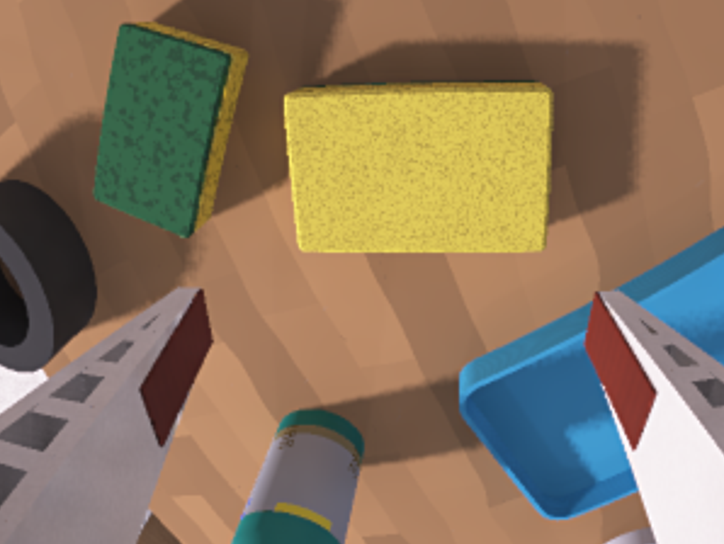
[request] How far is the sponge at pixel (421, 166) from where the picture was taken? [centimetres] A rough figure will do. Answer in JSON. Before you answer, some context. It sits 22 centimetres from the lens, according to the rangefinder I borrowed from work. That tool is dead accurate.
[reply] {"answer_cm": 22}
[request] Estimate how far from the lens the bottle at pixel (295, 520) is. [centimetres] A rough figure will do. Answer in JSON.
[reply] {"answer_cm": 25}
